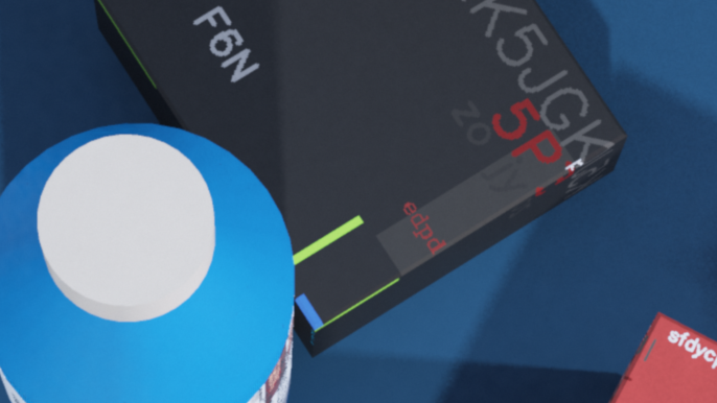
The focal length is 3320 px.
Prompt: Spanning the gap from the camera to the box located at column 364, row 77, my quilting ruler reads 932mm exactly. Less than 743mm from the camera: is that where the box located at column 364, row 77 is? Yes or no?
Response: no

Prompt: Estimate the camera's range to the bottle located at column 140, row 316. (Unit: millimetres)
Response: 769mm

